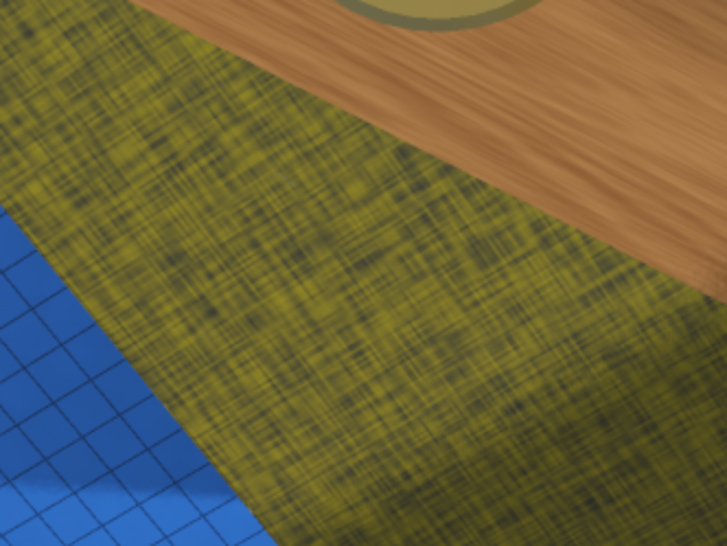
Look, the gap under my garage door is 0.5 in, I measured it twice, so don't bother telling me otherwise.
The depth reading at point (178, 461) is 49 in.
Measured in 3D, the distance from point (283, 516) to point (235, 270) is 3.2 in.
